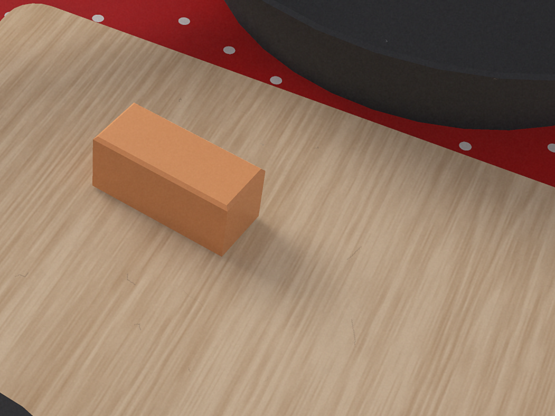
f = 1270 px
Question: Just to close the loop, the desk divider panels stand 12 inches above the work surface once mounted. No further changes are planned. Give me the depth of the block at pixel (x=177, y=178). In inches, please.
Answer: 15.4 inches

